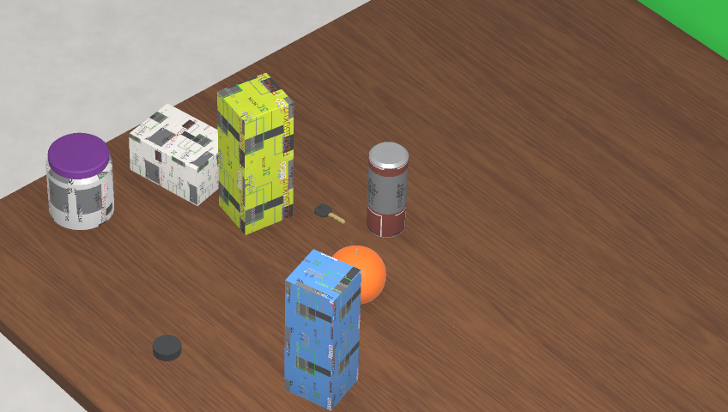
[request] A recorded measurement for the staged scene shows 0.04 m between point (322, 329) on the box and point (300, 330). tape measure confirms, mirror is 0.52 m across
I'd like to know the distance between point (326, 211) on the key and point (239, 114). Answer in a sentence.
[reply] The 3D distance between point (326, 211) on the key and point (239, 114) comes to 0.26 m.
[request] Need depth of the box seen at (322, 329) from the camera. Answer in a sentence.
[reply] The camera sees the box seen at (322, 329) at a depth of 3.78 m.
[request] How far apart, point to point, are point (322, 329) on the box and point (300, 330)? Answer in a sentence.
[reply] In the real scene, point (322, 329) on the box and point (300, 330) are separated by 0.04 m, point to point.
